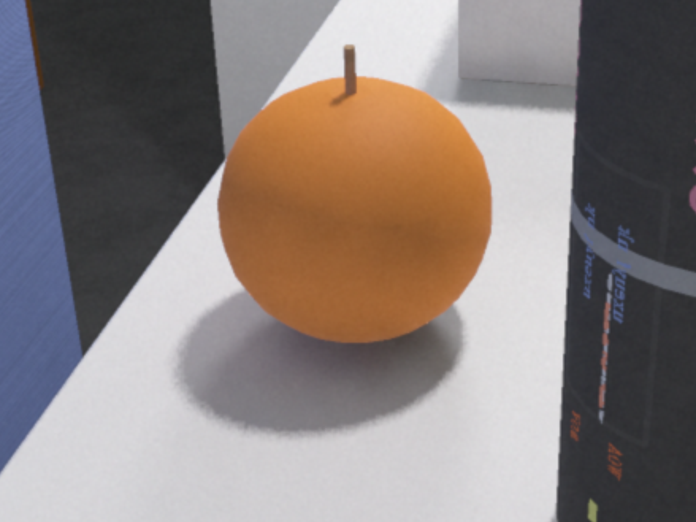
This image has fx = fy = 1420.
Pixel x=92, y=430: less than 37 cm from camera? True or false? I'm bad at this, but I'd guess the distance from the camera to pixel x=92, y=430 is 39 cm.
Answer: True
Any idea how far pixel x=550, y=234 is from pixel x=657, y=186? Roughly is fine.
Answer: 16 cm
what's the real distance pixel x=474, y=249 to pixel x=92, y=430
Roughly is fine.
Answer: 9 cm
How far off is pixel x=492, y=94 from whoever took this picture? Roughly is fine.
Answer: 43 cm
